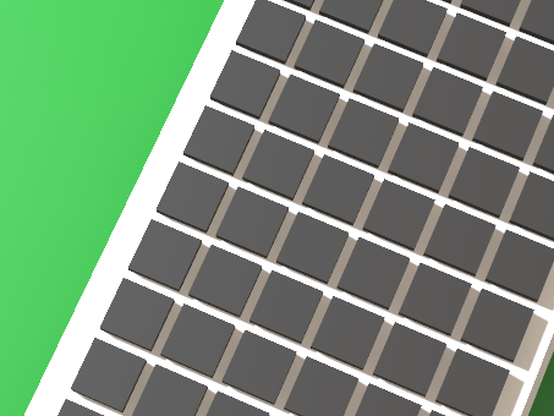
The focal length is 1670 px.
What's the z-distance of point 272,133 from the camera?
49 cm
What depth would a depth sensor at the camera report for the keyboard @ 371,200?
48.7 cm
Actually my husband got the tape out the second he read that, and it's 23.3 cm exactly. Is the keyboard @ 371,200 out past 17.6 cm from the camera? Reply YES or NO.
YES
